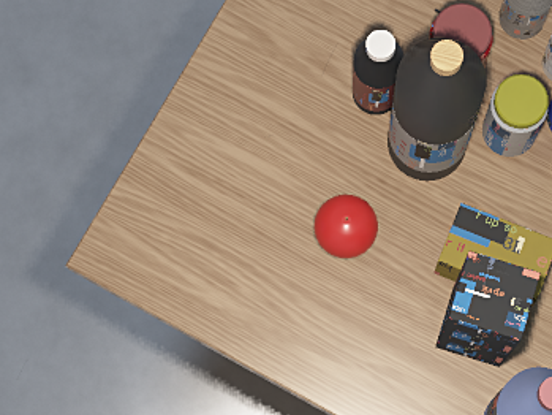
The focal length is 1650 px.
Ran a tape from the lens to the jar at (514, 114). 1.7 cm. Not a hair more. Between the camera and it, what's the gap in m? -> Roughly 1.7m. The 1.7 cm figure must have the wrong number or unit.
